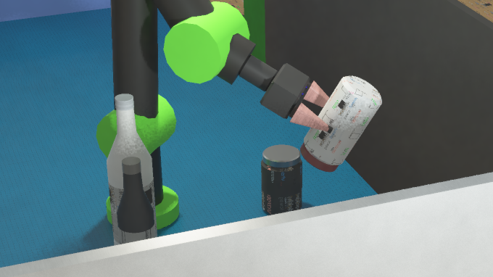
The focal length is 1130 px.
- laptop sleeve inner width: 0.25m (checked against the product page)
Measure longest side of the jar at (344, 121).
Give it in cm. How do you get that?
Depth ~ 185.8 cm
Opposite edges: (312, 165), (367, 82)
Apparent span = sqrt((367 - 312)**2 + (165 - 82)**2) = 100 px
Real span = depth * apparent span / focal length = 185.8 * 100 / 1130 = 16.4 cm
